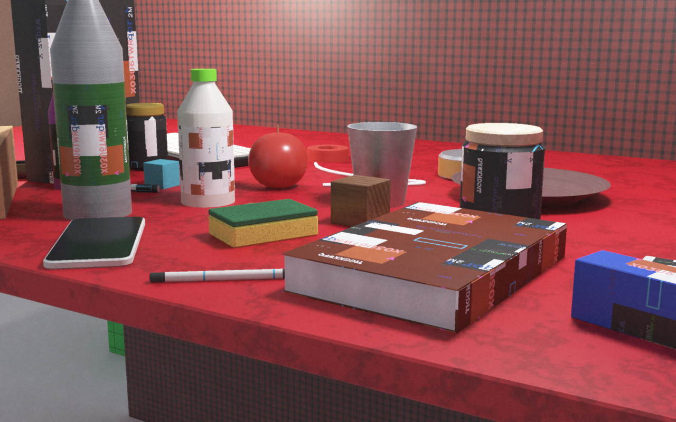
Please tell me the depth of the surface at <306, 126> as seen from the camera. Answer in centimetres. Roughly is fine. approx. 162cm
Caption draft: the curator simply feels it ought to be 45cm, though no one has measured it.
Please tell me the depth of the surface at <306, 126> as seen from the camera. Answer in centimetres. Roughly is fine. approx. 162cm
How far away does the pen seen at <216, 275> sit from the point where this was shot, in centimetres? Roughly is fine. approx. 67cm
